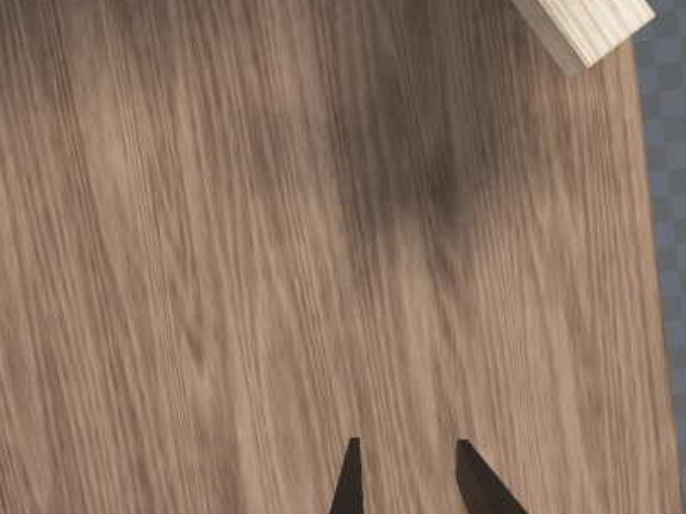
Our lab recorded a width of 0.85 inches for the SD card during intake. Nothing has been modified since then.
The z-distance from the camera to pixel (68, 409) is 10 inches.
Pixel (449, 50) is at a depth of 10 inches.
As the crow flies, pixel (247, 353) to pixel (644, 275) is 6 inches.
